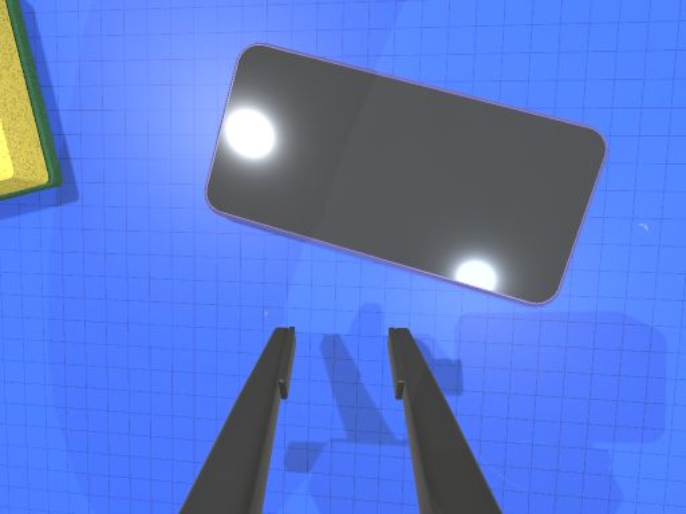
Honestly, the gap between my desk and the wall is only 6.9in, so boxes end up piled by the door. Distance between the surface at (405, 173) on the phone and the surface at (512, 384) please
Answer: 3.9in
